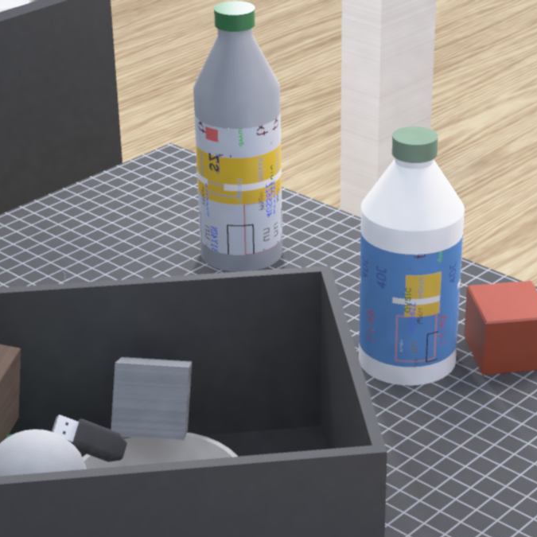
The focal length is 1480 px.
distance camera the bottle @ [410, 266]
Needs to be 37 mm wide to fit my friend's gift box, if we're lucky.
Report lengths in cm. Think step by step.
True size ≈ 6.7 cm
Edge pixels: (360, 254), (460, 257)
Apparent size = √((460 - 360)² + (257 - 254)²) = 100 px
Distance from the camera = focal length · true size / apparent size = 1480 · 6.7 / 100 = 99.2 cm
